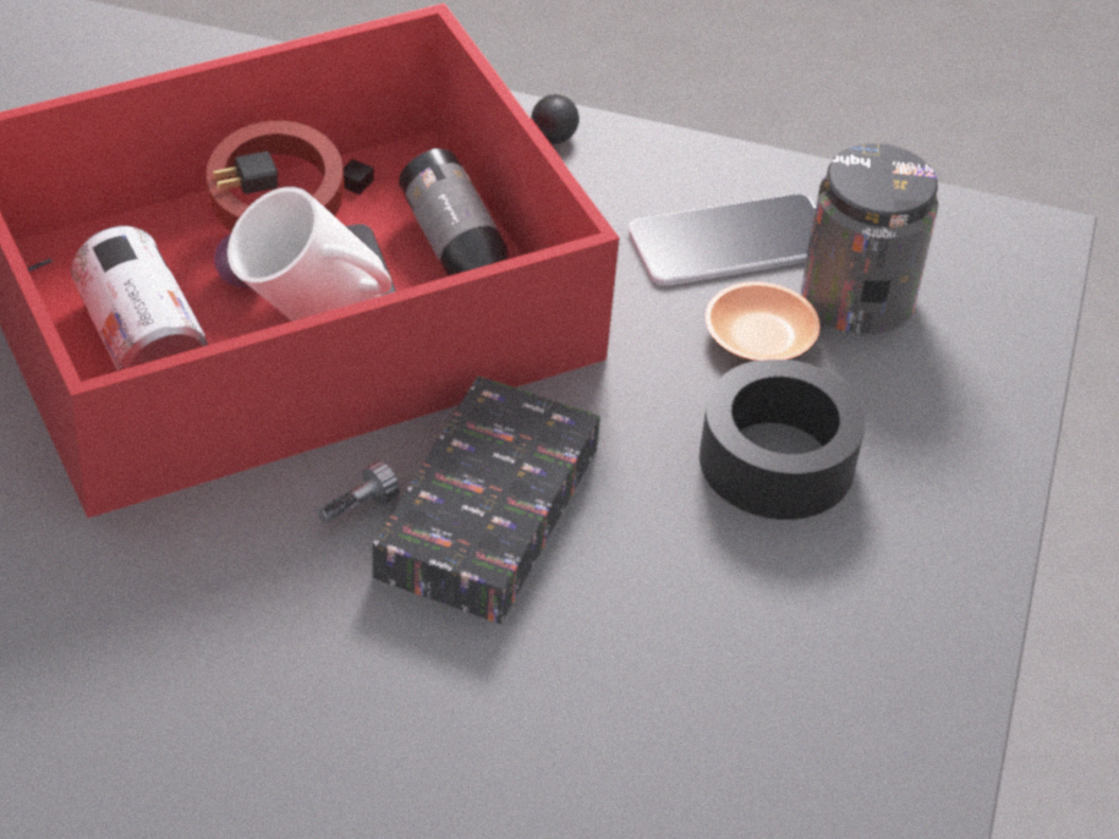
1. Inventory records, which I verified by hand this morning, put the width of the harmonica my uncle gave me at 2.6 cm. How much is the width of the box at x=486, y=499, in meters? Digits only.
0.1
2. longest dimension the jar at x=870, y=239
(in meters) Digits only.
0.14
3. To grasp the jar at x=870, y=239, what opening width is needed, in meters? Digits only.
0.08
